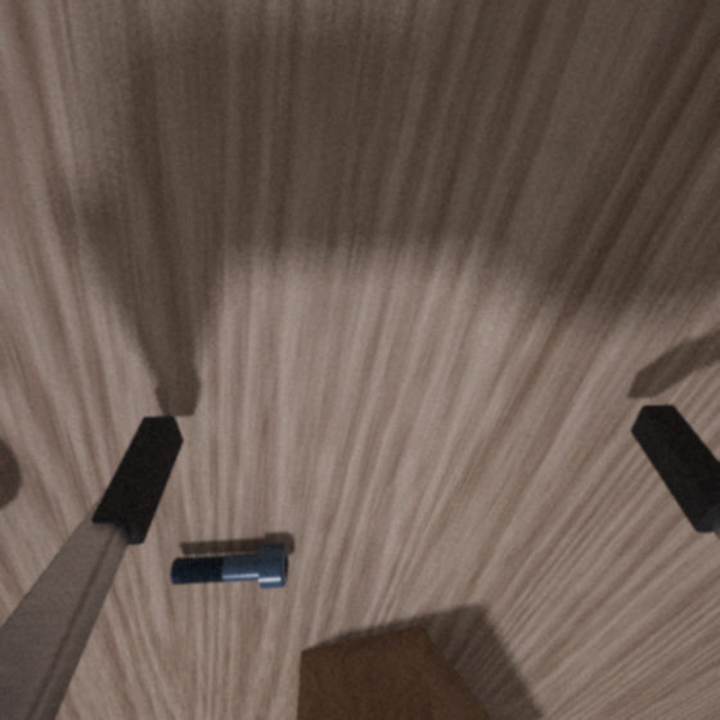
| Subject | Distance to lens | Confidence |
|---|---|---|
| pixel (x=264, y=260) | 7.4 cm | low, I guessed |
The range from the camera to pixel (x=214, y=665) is 19.9 cm.
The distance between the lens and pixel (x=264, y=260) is 8.9 cm.
